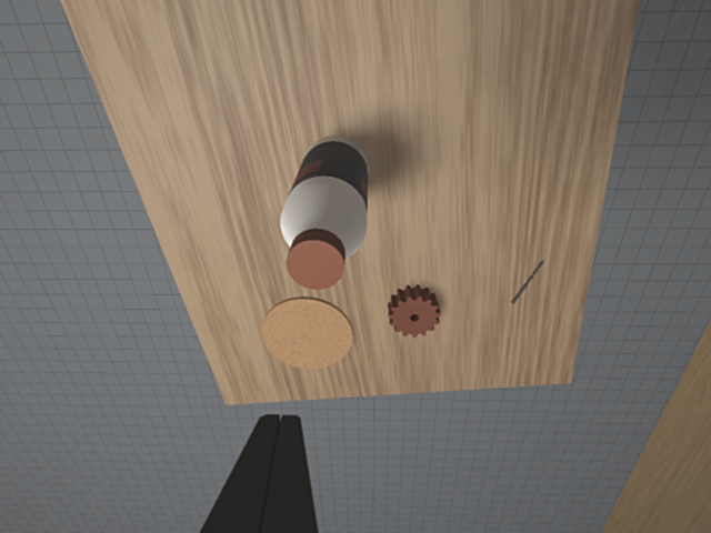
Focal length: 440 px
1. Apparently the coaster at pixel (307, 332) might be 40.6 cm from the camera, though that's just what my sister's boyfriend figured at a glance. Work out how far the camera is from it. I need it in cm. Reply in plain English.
Measured from the camera, the coaster at pixel (307, 332) is 43.9 cm away.
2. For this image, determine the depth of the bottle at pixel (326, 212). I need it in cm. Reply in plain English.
The distance between the lens and the bottle at pixel (326, 212) is 24 cm.
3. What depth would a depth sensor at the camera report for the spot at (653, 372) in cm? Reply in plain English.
Along the camera's viewing axis, the spot at (653, 372) is 45.8 cm out.
